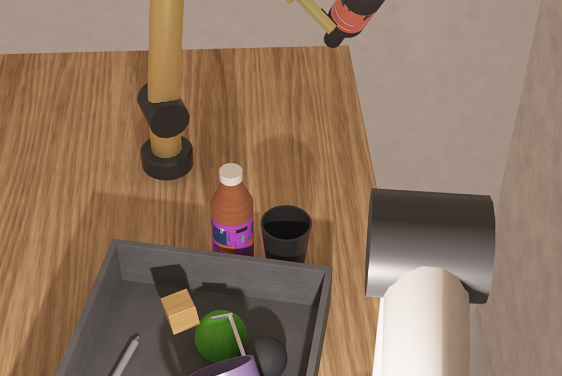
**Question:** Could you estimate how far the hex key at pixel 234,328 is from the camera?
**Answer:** Maybe 125.1 cm.

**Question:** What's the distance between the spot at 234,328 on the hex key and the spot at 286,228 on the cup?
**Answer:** I'd say 19.2 cm.

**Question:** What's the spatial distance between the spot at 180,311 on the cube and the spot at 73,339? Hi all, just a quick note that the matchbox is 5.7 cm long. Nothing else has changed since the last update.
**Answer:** They're about 13.3 cm apart.

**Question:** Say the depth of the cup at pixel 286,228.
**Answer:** 138.8 cm from the camera.

